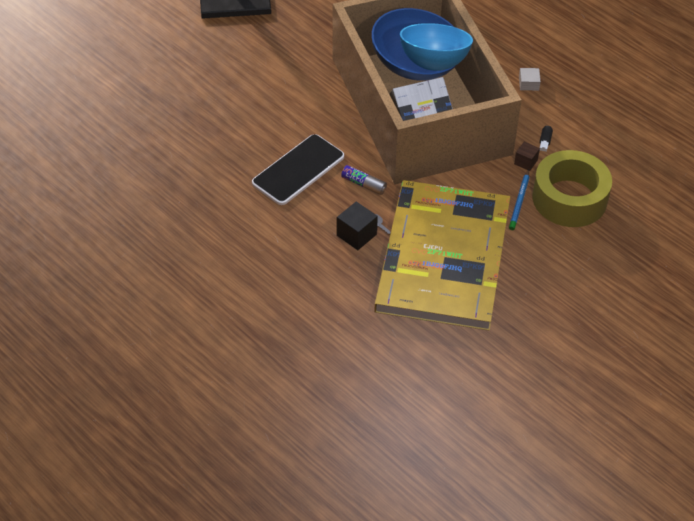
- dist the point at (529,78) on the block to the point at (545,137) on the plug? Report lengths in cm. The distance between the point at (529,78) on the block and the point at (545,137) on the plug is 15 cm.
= 15
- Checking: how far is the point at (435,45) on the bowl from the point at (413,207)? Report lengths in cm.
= 34
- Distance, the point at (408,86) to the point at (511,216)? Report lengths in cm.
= 32
